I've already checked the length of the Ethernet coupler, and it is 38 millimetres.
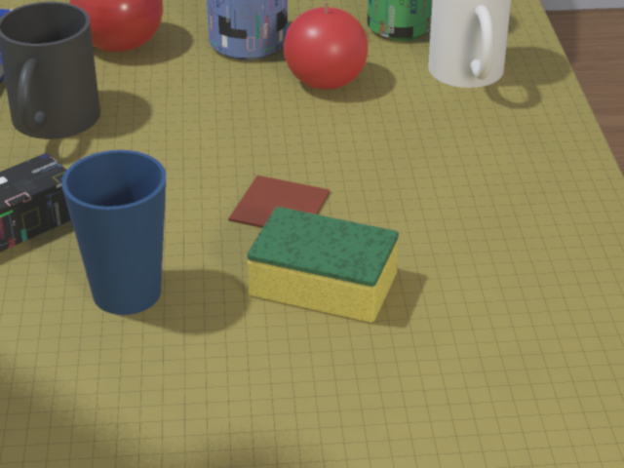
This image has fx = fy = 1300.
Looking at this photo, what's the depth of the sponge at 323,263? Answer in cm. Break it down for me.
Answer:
Physical span: about 10.1 cm
Opposite edges: (251, 247), (393, 278)
Apparent span = sqrt((393 - 251)^2 + (278 - 247)^2) = 145 px
Distance = focal length * physical span / apparent span = 1300 * 10.1 / 145 = 90.6 cm
